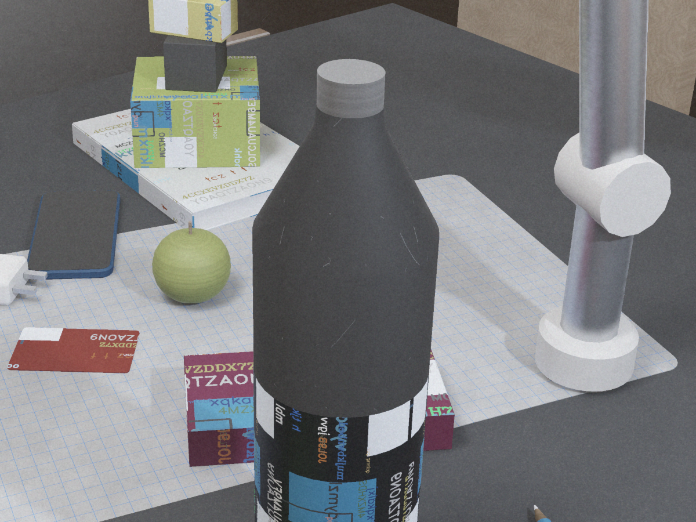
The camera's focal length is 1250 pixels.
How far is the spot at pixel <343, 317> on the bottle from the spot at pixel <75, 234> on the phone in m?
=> 0.525 m
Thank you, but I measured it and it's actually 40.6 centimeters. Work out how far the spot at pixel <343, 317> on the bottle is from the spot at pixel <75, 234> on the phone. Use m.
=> 0.406 m
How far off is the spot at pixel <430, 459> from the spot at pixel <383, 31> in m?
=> 0.626 m
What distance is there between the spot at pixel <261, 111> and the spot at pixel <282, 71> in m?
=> 0.088 m
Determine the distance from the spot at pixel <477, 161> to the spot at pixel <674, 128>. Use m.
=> 0.178 m
